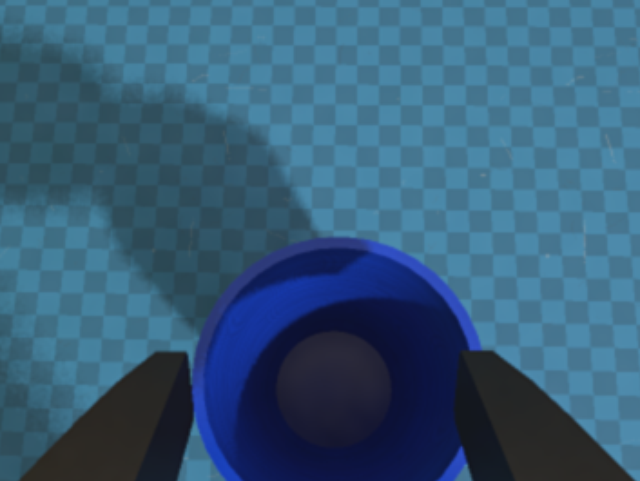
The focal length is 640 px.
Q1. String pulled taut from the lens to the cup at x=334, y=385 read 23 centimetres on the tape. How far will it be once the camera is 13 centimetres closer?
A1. It works out to 10 centimetres.

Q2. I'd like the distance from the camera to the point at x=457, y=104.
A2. Seen from the camera, the point at x=457, y=104 lies at a depth of 26.1 centimetres.

